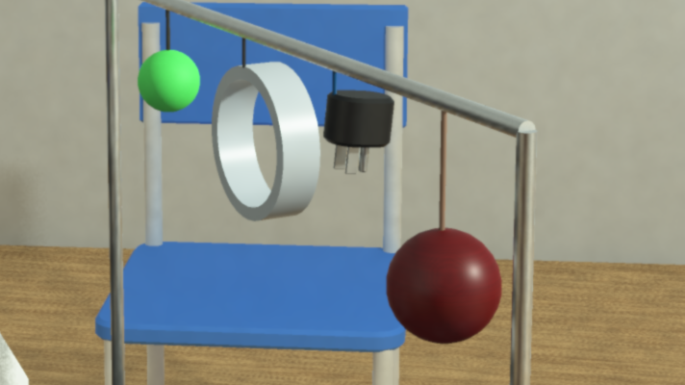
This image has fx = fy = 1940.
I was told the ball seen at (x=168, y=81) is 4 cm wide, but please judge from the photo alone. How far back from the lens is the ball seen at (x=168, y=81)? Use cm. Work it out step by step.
True size ≈ 3.9 cm
Edge pixels: (146, 59), (190, 102)
Size in the image = √((190 - 146)² + (102 - 59)²) = 62 px
Depth = focal length × true size / size in the image = 1940 × 3.9 / 62 = 122.0 cm
